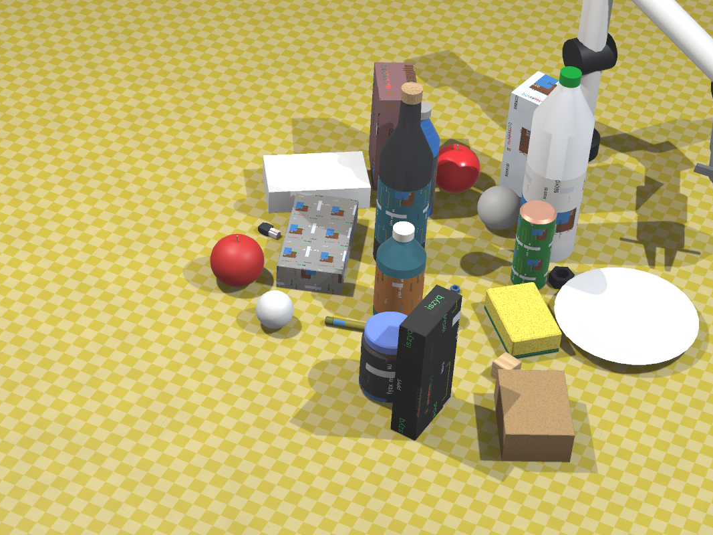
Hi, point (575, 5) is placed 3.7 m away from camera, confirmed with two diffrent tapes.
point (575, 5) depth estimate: 3.7 m
